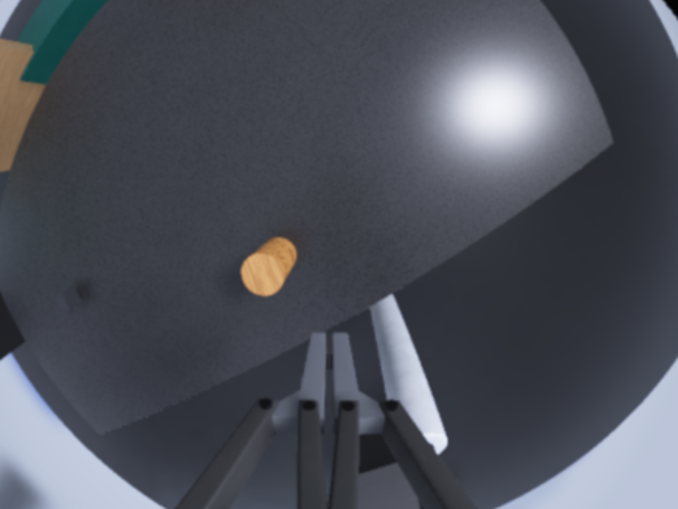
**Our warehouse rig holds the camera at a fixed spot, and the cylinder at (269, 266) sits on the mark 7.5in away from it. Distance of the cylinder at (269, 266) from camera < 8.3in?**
yep

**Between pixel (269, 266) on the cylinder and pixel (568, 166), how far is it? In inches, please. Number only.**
13.1

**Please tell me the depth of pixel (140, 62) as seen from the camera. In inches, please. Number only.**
7.4

